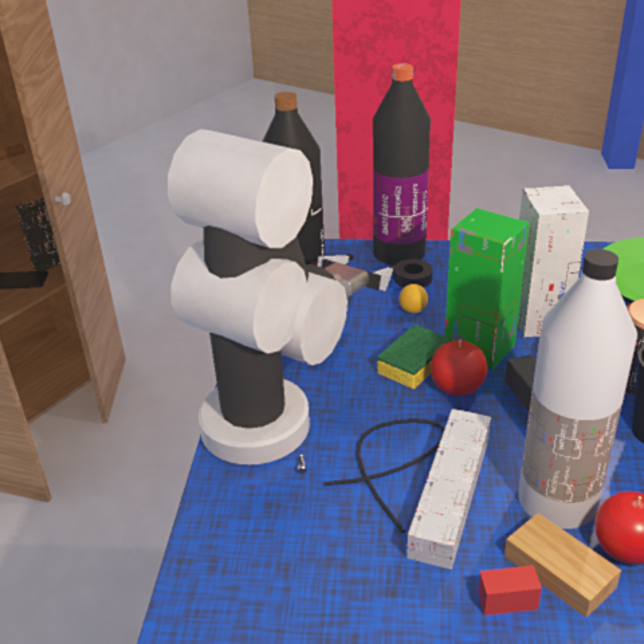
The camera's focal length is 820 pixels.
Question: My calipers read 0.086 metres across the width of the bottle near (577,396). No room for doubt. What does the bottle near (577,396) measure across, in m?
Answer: 0.086 metres wide.

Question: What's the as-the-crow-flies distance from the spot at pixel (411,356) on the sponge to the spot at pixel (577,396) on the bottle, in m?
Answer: 0.347 metres

